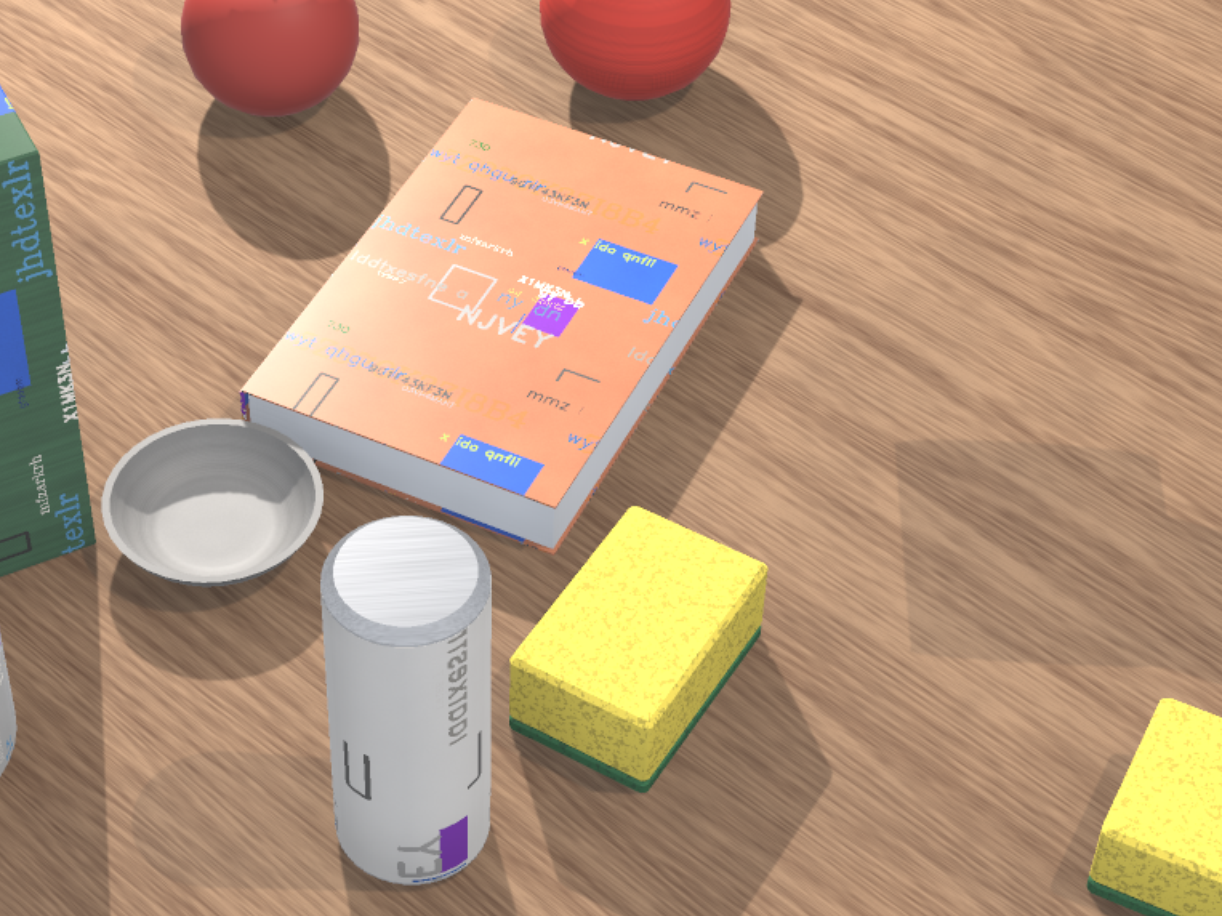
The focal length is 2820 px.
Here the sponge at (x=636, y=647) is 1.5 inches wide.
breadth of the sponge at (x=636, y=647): 1.5 inches.
